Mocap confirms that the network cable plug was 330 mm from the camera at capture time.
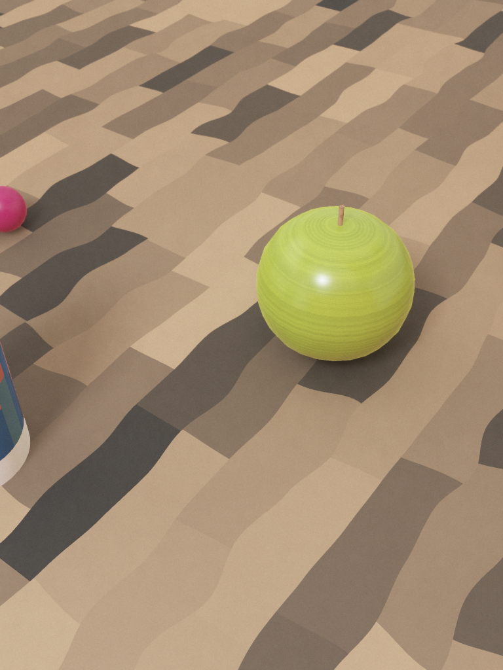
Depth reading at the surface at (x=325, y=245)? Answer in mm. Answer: 355 mm
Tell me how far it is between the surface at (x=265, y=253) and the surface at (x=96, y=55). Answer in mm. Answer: 390 mm
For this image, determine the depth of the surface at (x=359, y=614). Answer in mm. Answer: 300 mm
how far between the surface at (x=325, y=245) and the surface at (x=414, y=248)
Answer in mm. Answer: 134 mm
